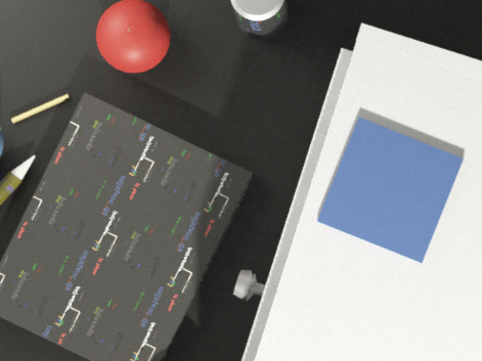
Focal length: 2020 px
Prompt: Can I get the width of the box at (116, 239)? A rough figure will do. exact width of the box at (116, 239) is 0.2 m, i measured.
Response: 0.2 m

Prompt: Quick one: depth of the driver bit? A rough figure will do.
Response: about 2.2 m

